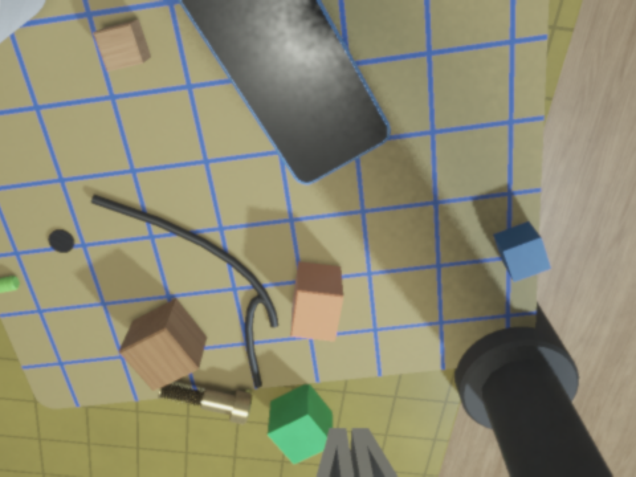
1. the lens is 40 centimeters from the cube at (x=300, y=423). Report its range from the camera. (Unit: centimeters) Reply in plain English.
According to the information above, 40 cm.
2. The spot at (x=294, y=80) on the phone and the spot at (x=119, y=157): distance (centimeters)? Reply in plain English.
I get 11.3 cm.
